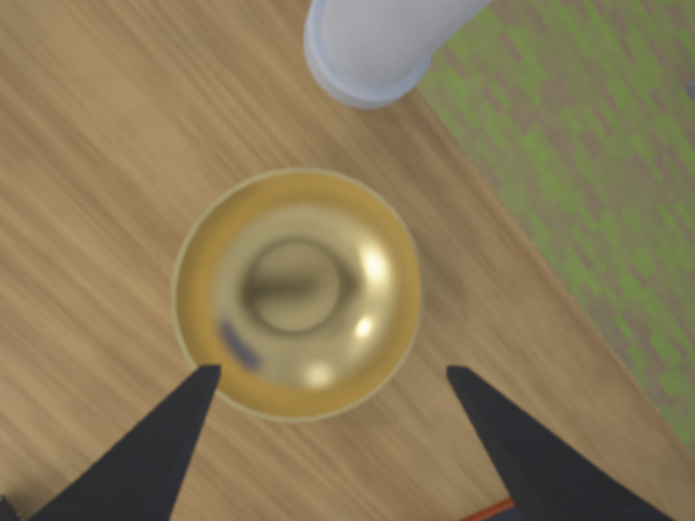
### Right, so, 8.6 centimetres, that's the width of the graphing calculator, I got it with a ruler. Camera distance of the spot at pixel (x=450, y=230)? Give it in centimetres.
30.8 centimetres

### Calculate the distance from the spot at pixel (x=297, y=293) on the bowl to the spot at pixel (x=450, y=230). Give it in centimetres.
12.9 centimetres

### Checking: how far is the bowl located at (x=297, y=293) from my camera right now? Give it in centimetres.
27.5 centimetres

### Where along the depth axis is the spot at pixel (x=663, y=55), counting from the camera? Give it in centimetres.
142.2 centimetres

